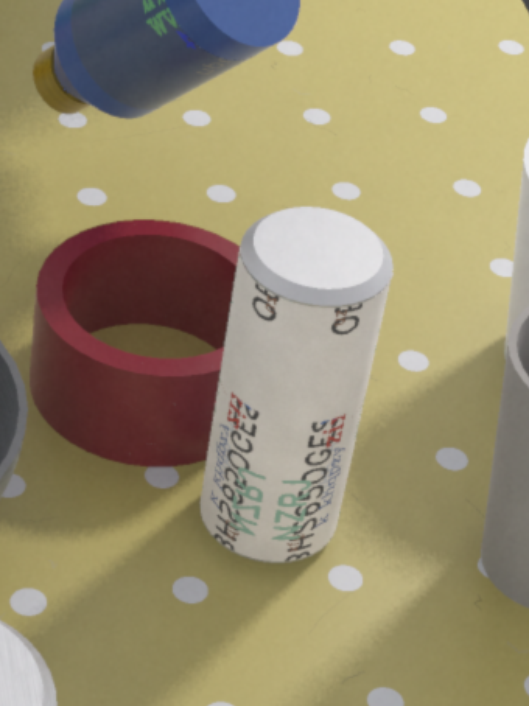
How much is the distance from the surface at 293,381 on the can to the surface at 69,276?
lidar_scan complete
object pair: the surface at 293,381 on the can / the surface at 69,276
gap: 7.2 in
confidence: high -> 7.2 in
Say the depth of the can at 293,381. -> about 35.3 in
